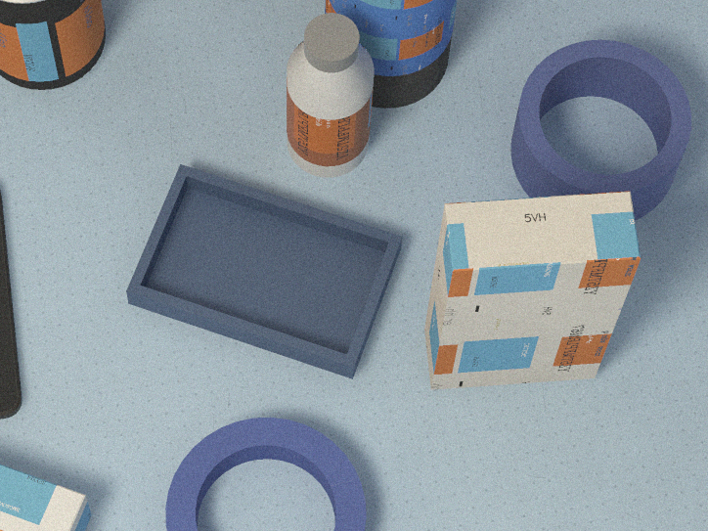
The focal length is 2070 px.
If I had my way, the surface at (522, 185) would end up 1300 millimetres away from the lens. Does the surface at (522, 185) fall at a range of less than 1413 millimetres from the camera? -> yes
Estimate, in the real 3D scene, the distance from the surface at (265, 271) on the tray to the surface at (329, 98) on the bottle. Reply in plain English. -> My estimate is 116 millimetres.
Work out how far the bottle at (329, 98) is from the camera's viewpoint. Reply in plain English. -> Roughly 1141 millimetres from the viewpoint.
